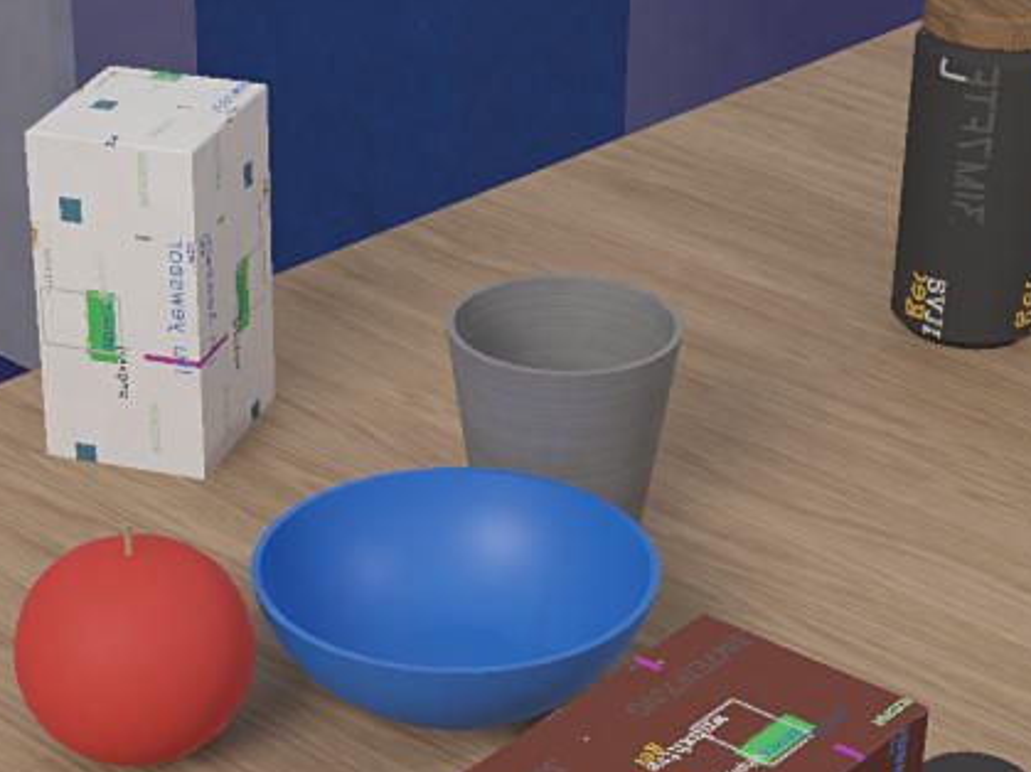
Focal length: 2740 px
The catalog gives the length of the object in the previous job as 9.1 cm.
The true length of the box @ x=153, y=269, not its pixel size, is 16 cm.
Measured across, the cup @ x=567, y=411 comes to 8 cm.
